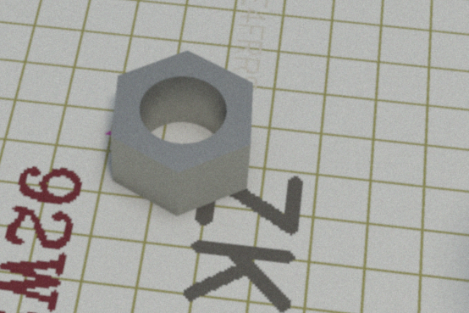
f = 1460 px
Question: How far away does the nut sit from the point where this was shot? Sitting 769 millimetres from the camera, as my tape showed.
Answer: 769 millimetres

